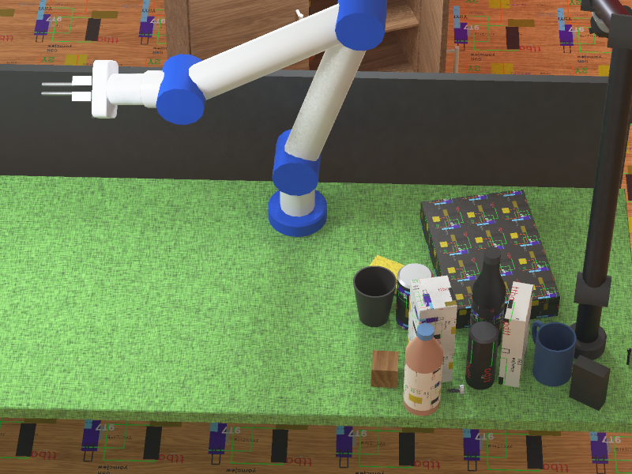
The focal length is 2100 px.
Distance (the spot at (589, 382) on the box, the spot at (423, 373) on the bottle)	0.3 m
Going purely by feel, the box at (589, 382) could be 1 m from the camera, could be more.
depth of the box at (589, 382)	3.7 m
